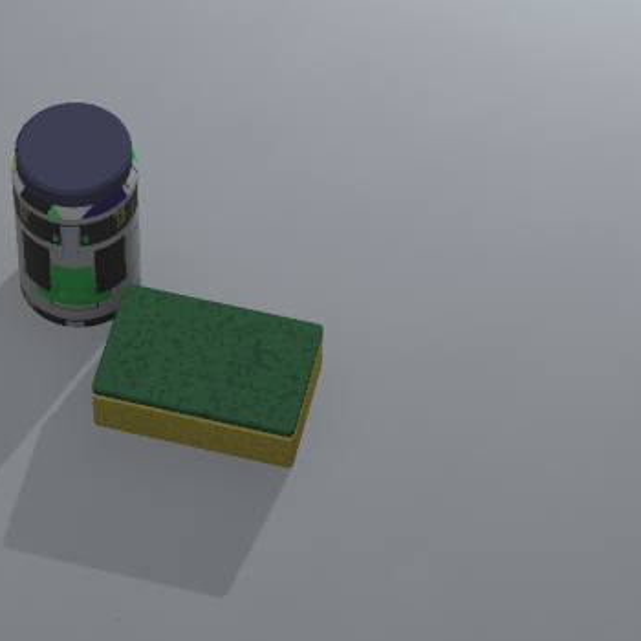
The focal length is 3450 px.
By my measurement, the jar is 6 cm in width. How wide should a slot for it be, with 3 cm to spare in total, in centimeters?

9

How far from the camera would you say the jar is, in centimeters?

167

